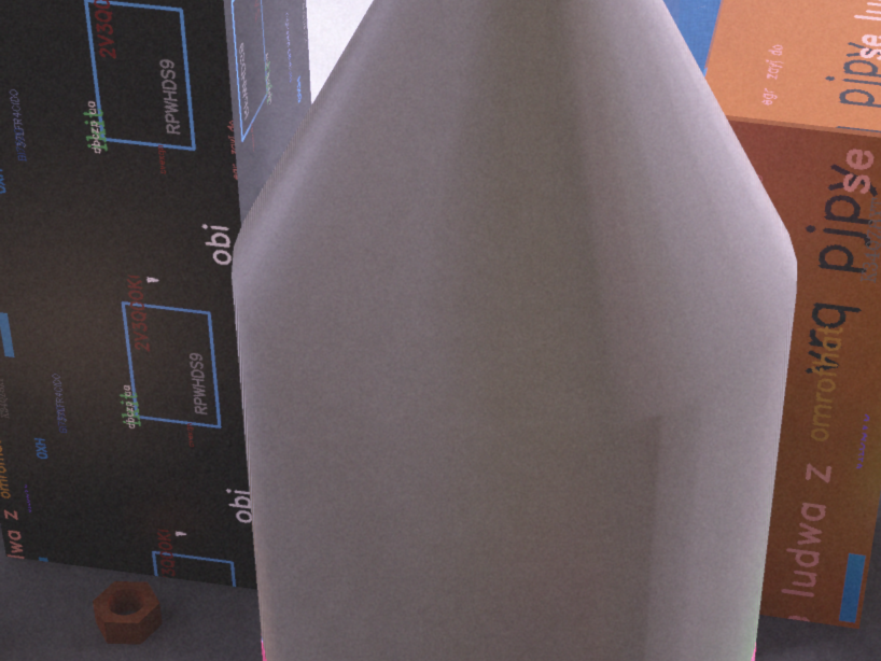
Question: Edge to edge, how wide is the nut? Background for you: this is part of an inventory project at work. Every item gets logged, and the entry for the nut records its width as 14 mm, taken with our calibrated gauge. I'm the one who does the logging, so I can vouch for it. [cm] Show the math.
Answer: Physical size ~ 1.4 cm (your figure)
There's nothing to calculate: the width is 1.4 cm.
